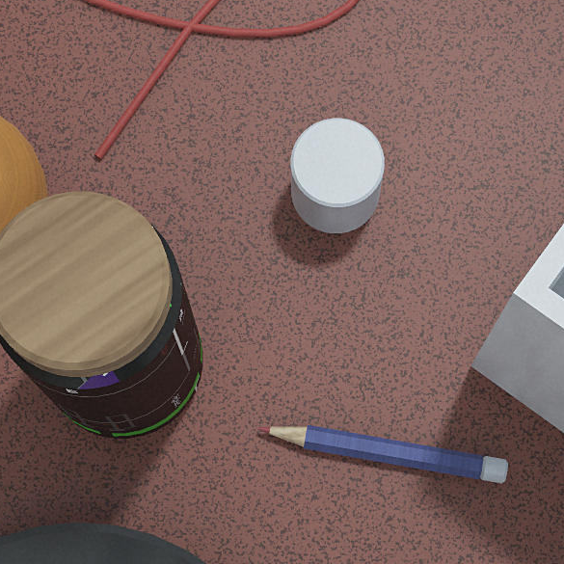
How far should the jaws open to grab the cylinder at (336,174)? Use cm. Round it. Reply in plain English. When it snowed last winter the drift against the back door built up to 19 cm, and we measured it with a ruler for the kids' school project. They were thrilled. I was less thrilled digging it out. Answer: In reality, the cylinder at (336,174) is 3 cm wide.
